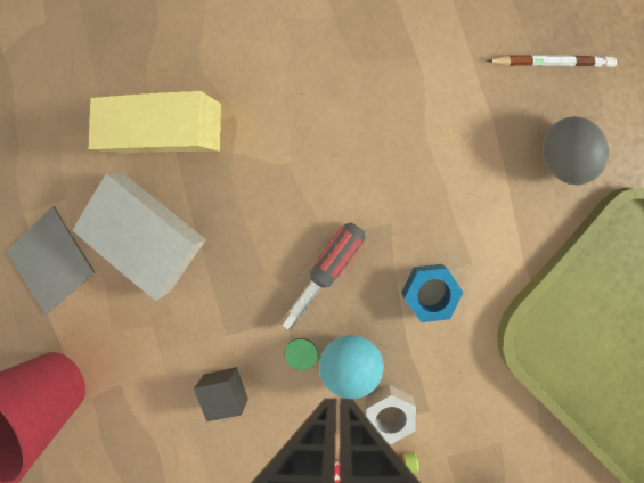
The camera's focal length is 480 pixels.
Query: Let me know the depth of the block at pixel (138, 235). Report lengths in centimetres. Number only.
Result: 28
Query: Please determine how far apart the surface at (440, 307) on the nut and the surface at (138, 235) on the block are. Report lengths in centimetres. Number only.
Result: 19.1
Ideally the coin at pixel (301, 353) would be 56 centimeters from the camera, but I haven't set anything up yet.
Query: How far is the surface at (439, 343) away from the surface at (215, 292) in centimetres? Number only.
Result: 15
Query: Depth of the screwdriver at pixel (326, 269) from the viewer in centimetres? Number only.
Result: 28.8
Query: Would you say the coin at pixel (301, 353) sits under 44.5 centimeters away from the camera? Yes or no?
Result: Yes.
